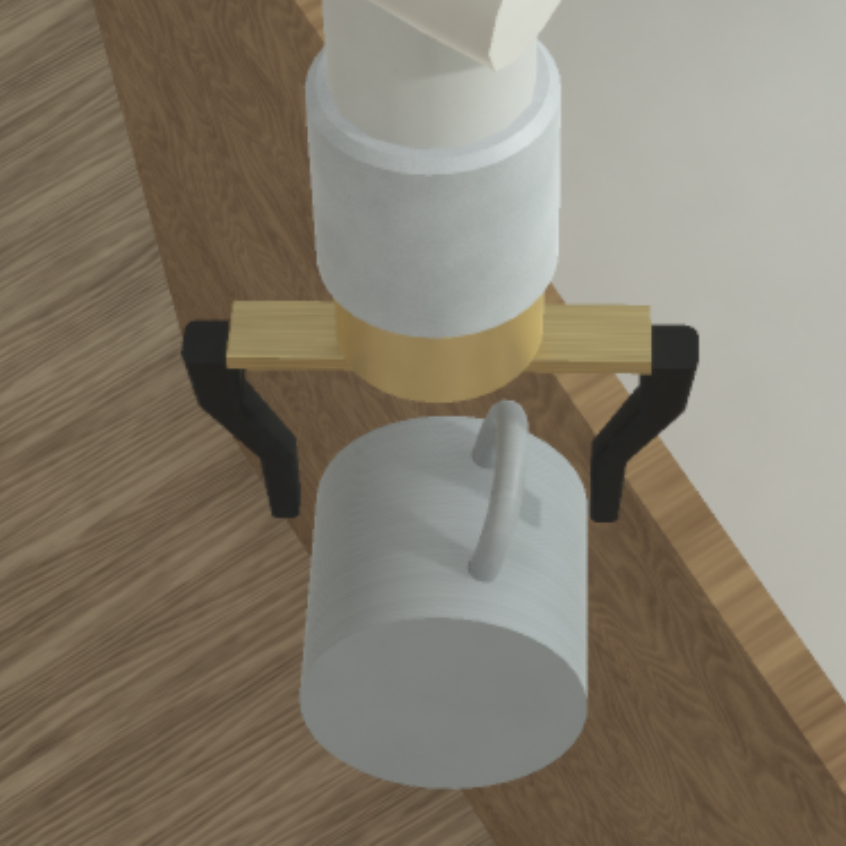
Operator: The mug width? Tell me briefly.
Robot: The mug measures 9 cm across.
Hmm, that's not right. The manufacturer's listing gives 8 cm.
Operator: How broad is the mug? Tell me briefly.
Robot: Measured across, the mug comes to 8 cm.
